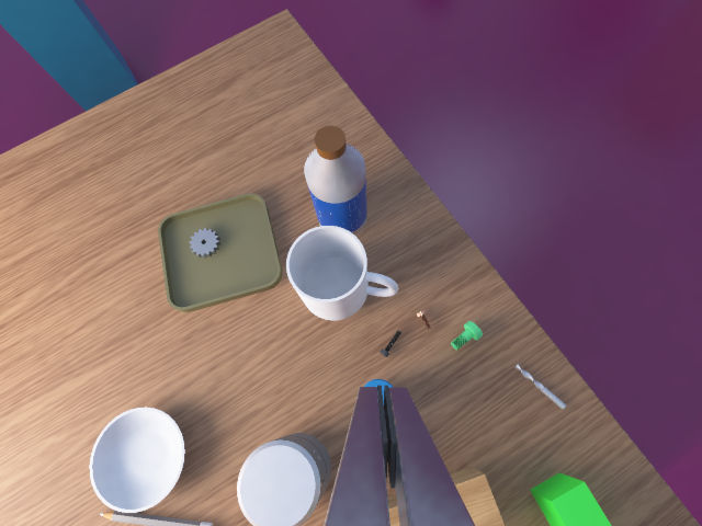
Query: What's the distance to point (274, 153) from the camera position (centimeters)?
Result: 60.1cm.
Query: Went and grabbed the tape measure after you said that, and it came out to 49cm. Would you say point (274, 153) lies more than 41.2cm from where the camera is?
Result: Yes.
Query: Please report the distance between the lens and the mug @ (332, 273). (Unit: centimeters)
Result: 43.6cm.
